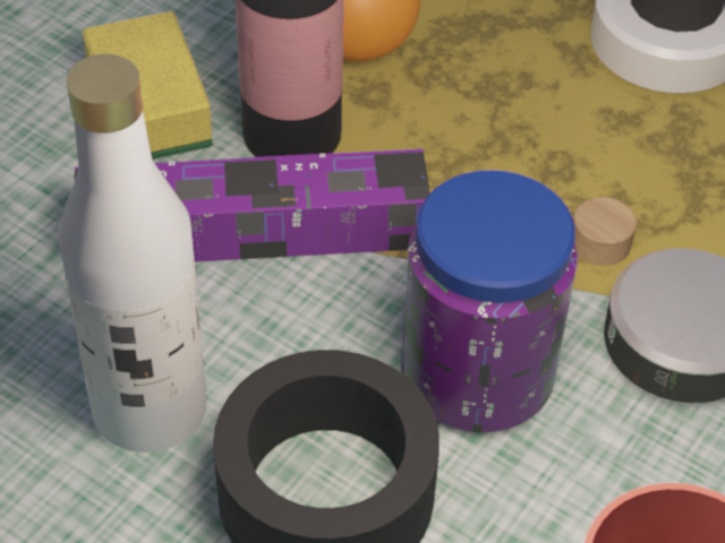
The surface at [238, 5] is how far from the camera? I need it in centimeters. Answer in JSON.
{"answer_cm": 87}
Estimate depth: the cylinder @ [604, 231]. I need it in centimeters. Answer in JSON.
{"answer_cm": 88.7}
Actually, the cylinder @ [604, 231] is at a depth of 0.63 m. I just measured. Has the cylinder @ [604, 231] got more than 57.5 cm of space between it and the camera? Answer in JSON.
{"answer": true}
